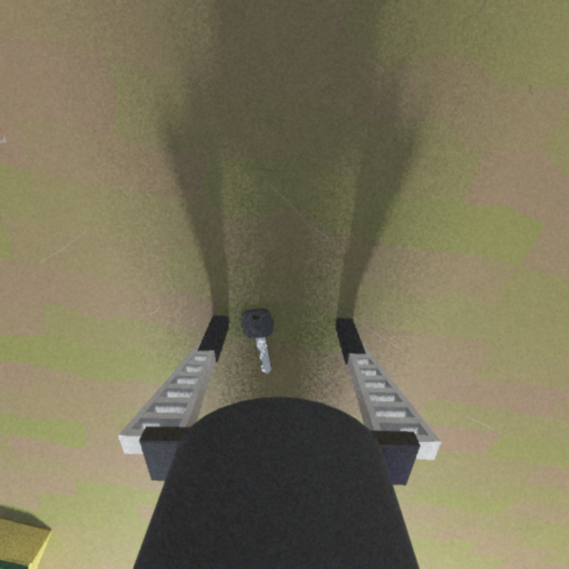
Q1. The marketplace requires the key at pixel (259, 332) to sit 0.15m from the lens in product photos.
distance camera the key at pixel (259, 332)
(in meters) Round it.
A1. about 0.17m

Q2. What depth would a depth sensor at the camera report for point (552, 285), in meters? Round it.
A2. about 0.16m

